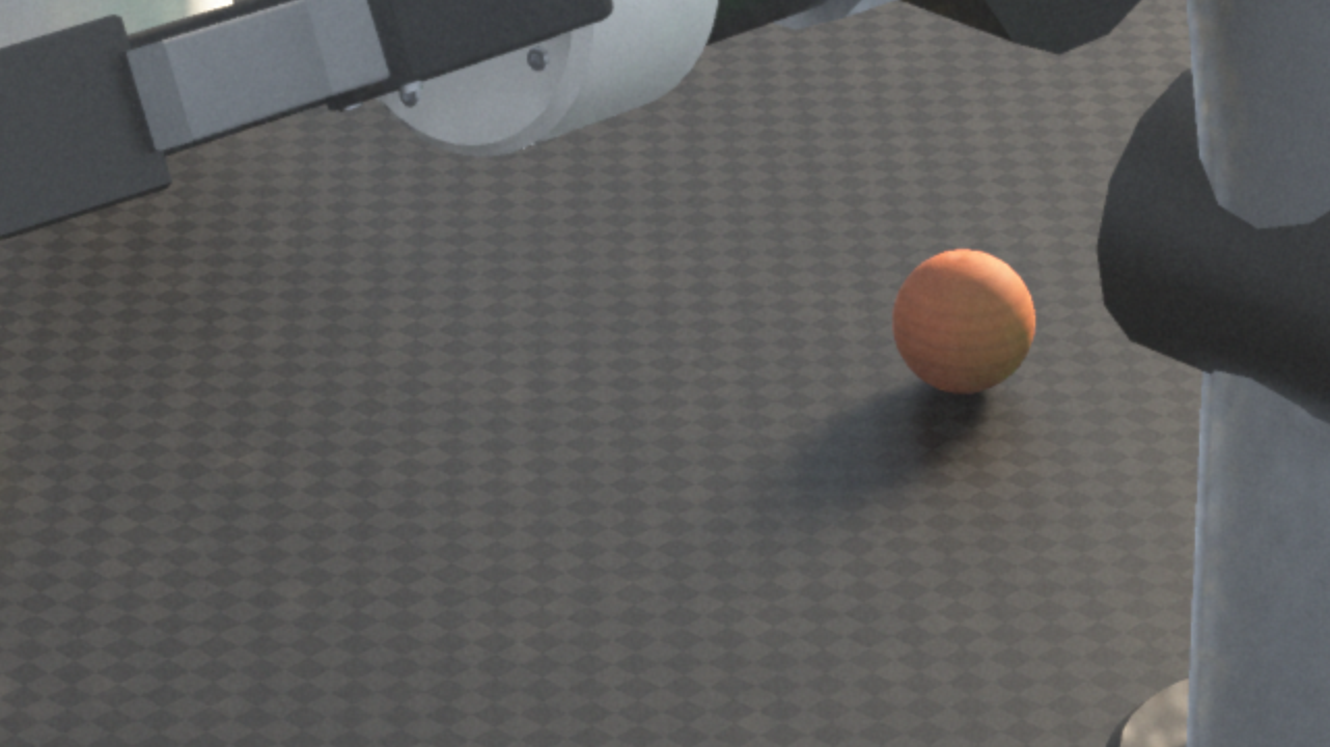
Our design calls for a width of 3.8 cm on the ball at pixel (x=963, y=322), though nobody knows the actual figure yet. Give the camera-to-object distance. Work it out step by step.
True span ≈ 4.2 cm
Edges: (893, 322), (1034, 322)
Span in the image = 1034 - 893 = 141 px
Focal length ≈ 5150 px
Distance = focal length × true span / span in the image = 5150 × 4.2 / 141 = 153.4 cm
